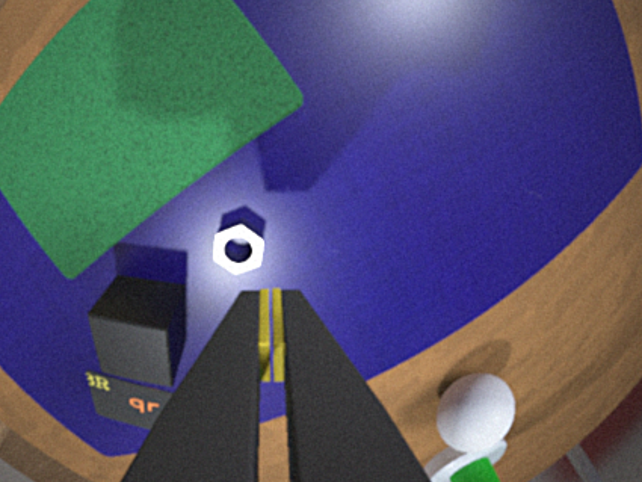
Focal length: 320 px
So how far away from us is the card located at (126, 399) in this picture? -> It's 16.9 cm away.
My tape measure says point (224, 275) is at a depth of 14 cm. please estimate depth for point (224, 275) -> The depth is 14 cm.
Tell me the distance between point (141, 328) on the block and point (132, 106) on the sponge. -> 8.1 cm
